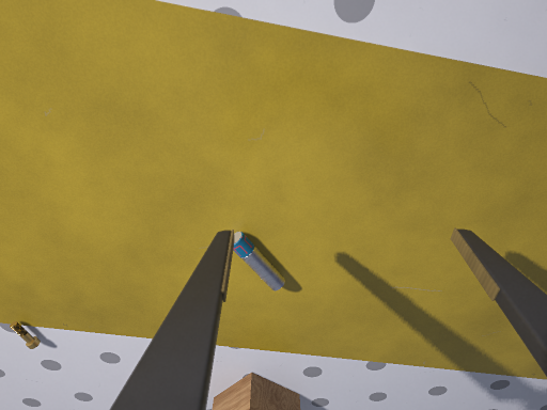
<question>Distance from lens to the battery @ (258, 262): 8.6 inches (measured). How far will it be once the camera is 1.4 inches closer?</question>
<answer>7.2 inches</answer>
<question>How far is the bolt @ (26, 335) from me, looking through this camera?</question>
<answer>Roughly 10.7 inches</answer>
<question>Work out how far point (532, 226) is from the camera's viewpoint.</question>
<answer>Roughly 8.5 inches</answer>
